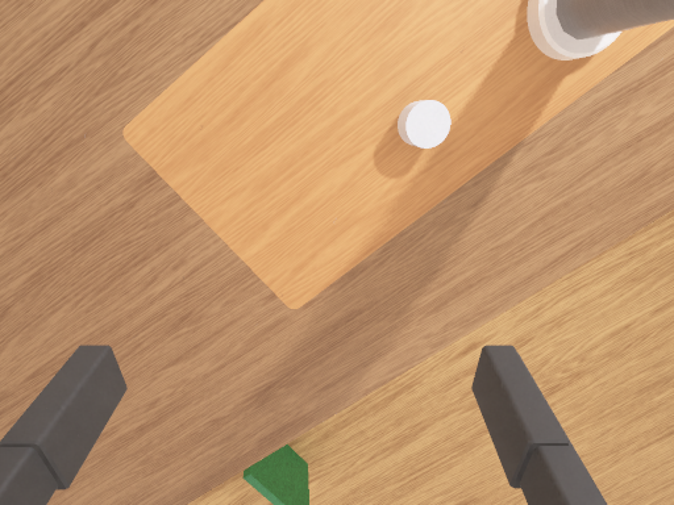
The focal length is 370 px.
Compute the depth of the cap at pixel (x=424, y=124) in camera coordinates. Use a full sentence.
Measured from the camera, the cap at pixel (x=424, y=124) is 33.2 cm away.

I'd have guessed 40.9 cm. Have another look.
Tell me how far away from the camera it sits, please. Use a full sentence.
In camera coordinates, the cap at pixel (x=424, y=124) has a depth of 33.2 cm.

